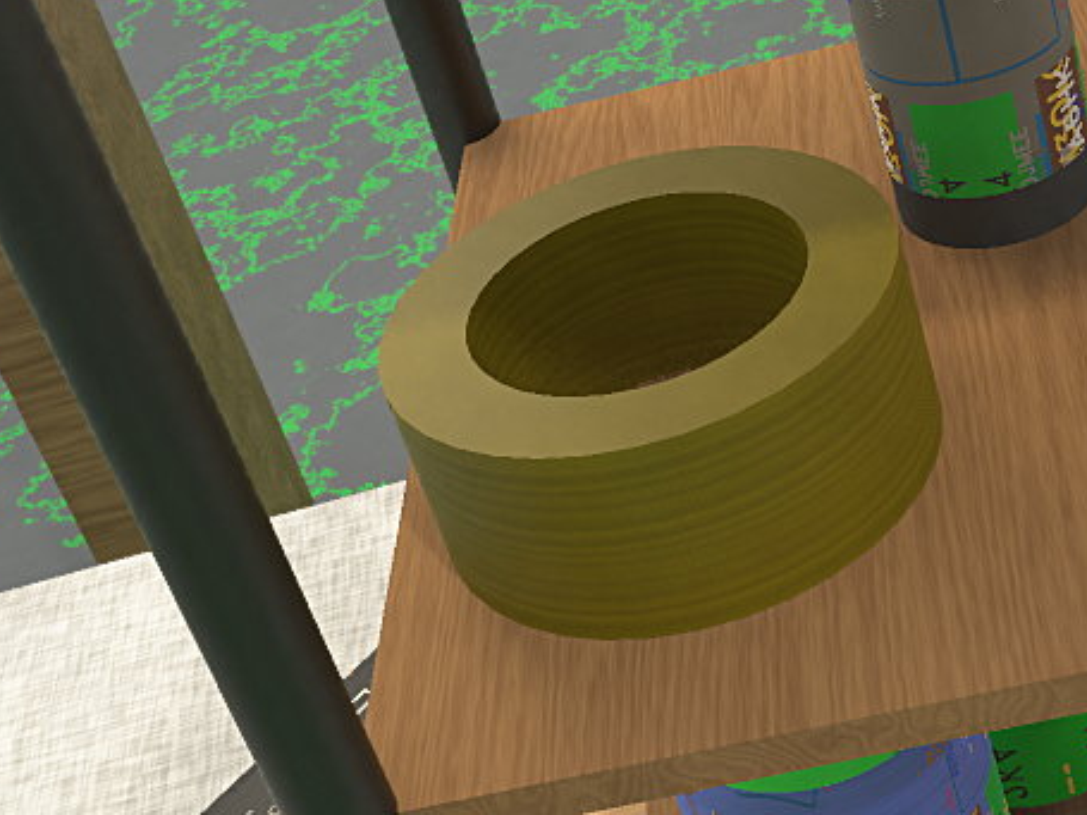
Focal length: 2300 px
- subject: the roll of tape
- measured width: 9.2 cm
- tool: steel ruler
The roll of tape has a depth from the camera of 37.7 cm.
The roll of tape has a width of 9.2 cm.
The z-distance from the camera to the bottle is 44.6 cm.
